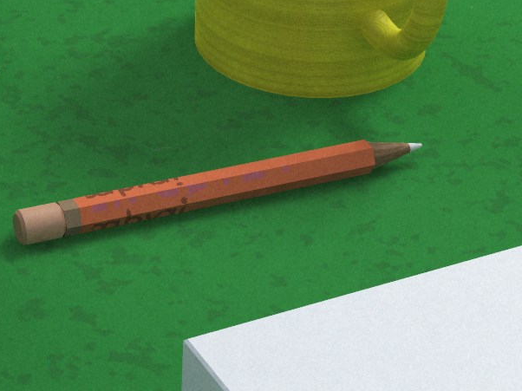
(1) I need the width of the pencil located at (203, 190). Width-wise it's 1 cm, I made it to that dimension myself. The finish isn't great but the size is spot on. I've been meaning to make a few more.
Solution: The width of the pencil located at (203, 190) is 1 cm.
